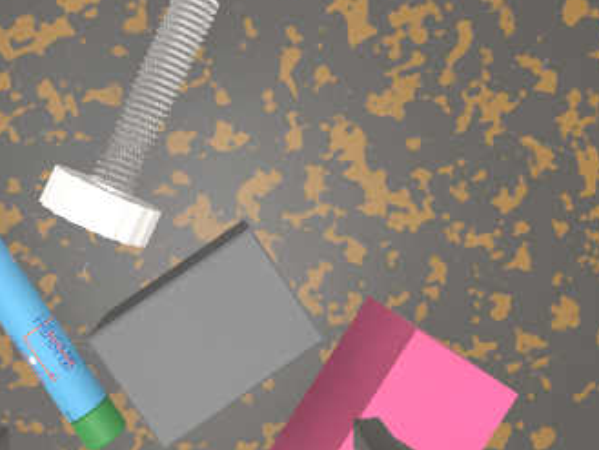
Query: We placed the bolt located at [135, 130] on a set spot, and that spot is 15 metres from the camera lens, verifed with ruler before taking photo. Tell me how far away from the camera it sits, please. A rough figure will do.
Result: Roughly 0.2 metres. The 15 metres figure must have the wrong number or unit.
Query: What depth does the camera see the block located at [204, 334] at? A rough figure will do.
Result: 0.19 metres.
